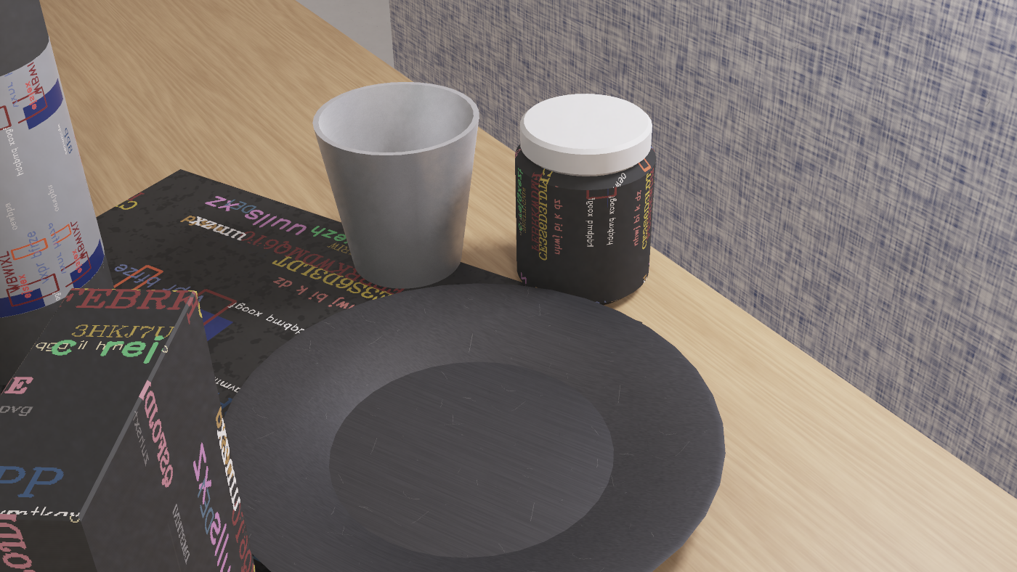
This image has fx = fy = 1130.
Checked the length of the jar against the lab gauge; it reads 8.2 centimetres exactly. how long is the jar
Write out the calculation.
Real size = 8.2 cm (from the question)
No estimate is needed, so the answer is 8.2 cm.
